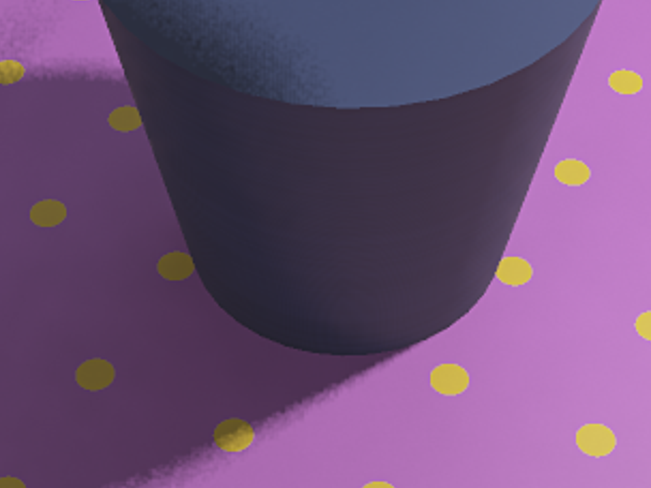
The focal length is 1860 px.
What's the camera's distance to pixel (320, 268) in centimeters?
35.4 centimeters

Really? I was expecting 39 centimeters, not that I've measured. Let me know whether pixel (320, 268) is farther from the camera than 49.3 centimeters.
no

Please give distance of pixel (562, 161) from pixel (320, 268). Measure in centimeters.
8.8 centimeters

